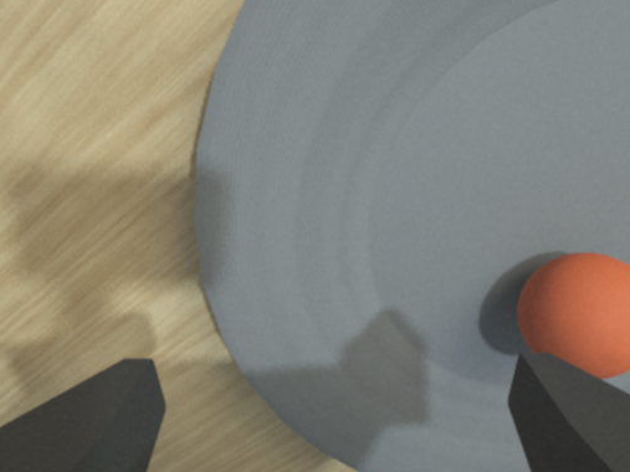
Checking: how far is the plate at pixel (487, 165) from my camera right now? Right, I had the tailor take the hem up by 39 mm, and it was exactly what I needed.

142 mm

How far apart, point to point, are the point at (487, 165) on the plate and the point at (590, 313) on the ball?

52 mm

